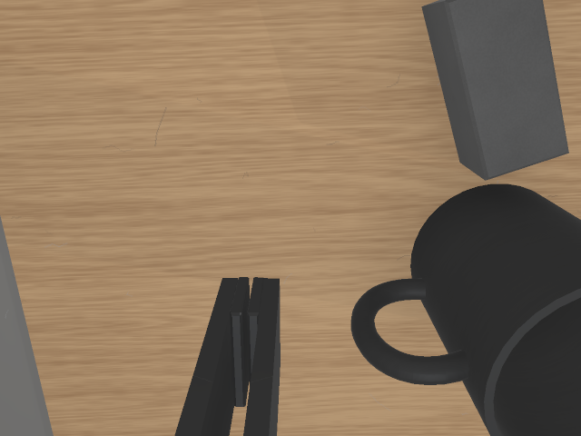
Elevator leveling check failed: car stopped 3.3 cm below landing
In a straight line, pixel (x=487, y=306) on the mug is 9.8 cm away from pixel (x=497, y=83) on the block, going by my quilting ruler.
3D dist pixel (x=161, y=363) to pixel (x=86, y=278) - 7 cm
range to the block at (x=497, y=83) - 22.3 cm
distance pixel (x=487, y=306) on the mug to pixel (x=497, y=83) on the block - 9.8 cm
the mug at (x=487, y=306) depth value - 19.6 cm
